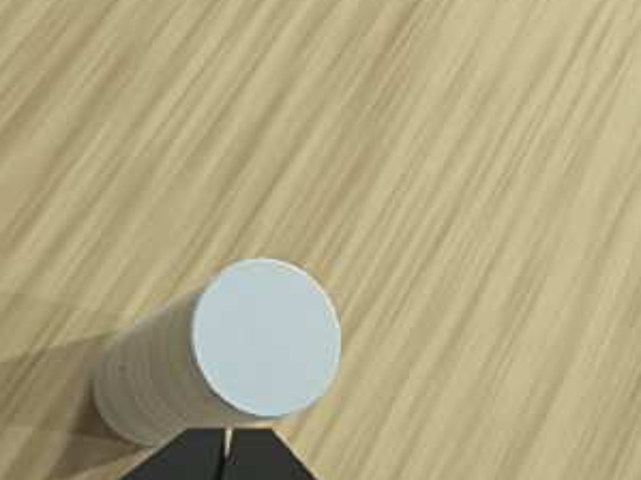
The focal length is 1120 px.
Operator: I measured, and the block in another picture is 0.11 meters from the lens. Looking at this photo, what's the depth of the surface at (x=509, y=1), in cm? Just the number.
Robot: 37.5
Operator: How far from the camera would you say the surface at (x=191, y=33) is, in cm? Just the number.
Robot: 32.4
